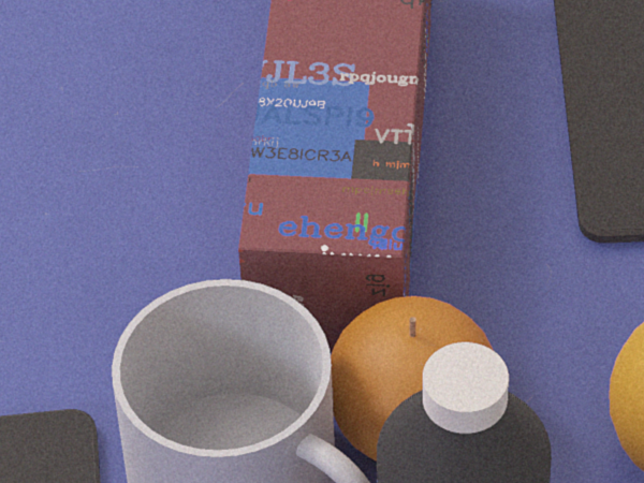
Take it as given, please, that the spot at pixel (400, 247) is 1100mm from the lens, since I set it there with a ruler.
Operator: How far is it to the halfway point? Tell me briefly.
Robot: It works out to 550mm.
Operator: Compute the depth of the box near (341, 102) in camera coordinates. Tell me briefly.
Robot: 1149mm from the camera.
